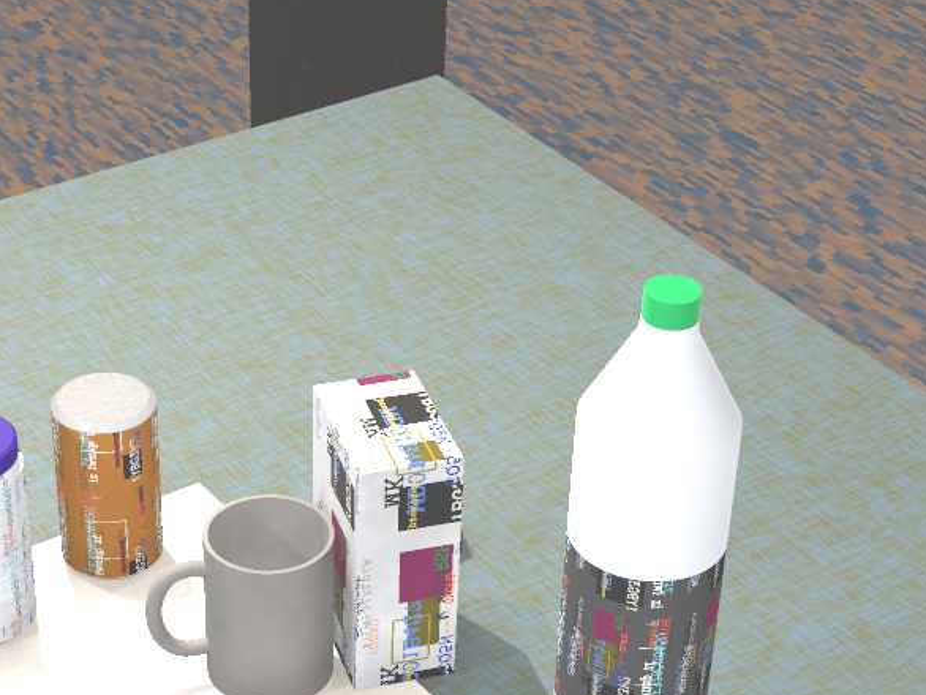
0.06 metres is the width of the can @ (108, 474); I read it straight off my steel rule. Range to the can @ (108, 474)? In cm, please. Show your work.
True size = 6.0 cm (from the question)
Edge pixels: (57, 478), (158, 473)
Size in the image = sqrt((158 - 57)^2 + (478 - 473)^2) = 101 px
Focal length: about 2320 px
Distance = focal length * true size / size in the image = 2320 * 6.0 / 101 = 137.8 cm
